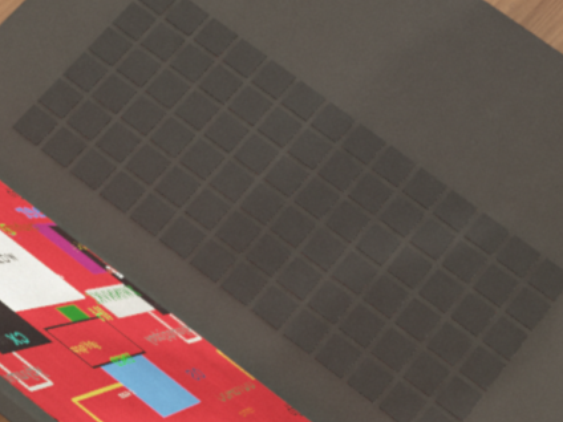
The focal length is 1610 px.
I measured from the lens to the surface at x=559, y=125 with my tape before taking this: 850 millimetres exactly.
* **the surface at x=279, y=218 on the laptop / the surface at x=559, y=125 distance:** 158 millimetres
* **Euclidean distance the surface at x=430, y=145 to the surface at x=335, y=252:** 80 millimetres
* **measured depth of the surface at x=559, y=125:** 850 millimetres
